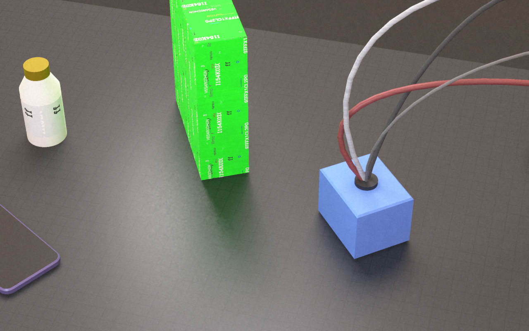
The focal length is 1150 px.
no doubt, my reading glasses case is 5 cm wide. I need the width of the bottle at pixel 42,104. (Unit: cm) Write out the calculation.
Distance ≈ 137.2 cm
Edge pixels: (21, 105), (62, 98)
Size in pixels = √((62 - 21)² + (105 - 98)²) = 42 px
Actual size = distance × size in pixels / focal length = 137.2 × 42 / 1150 = 5.0 cm
